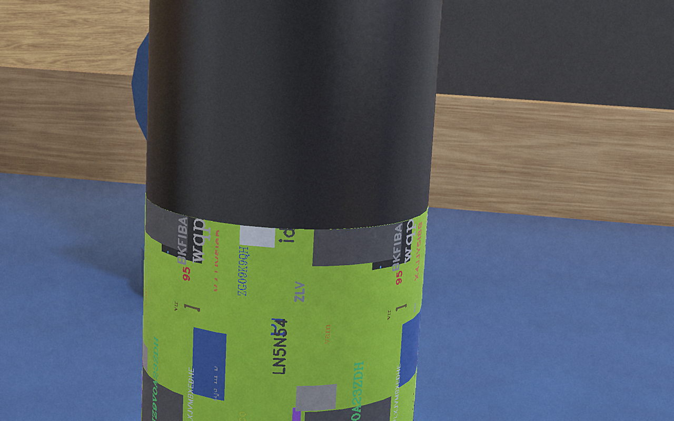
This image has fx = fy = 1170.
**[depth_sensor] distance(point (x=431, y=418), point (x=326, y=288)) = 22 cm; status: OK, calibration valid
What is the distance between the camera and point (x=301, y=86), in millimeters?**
239 mm from the camera.

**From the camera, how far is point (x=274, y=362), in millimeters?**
The camera is 251 mm from point (x=274, y=362).

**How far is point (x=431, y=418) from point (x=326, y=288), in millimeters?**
It's 220 mm.

